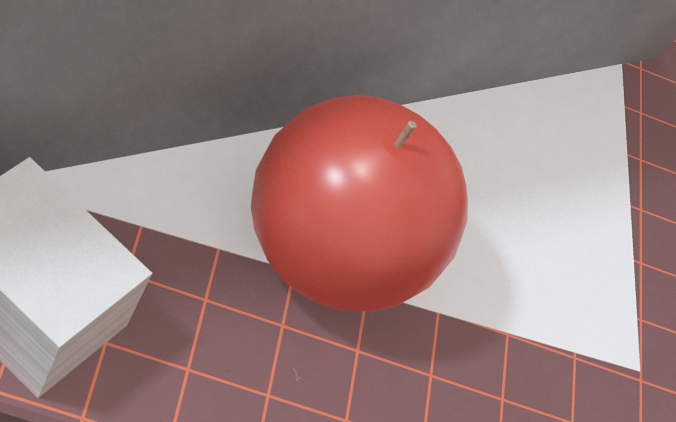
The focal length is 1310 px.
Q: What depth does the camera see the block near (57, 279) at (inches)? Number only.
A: 13.9
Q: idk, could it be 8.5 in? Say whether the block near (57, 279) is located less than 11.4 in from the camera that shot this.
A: nope
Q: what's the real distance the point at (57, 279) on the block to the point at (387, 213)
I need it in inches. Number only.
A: 3.7
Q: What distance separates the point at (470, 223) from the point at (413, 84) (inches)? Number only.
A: 2.1
